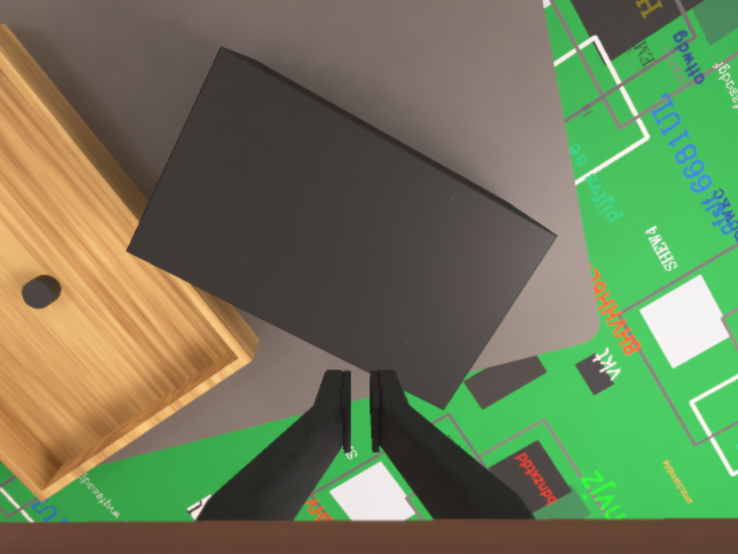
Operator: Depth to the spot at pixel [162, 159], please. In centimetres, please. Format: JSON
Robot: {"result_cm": 36.1}
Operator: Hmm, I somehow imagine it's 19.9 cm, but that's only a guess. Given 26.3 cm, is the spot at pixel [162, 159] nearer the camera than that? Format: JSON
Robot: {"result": false}
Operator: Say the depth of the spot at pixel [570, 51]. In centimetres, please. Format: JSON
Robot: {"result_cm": 35.1}
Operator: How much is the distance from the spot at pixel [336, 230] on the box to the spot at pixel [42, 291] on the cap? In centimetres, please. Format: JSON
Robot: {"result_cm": 20.6}
